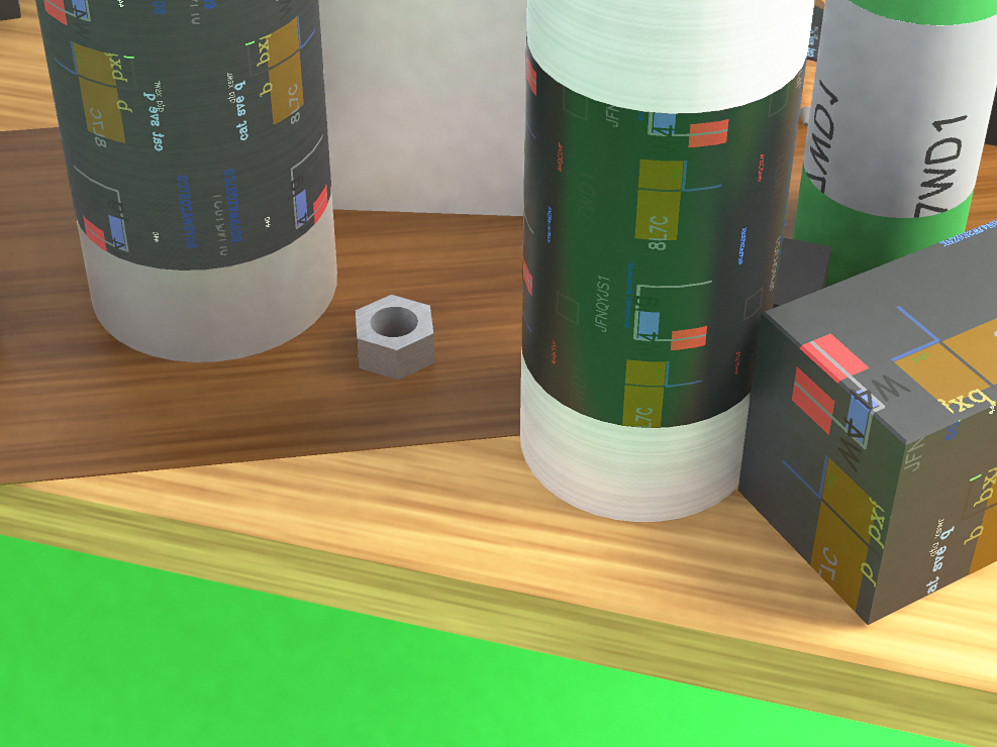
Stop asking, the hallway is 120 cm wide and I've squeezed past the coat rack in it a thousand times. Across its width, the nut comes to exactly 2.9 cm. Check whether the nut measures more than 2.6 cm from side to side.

yes

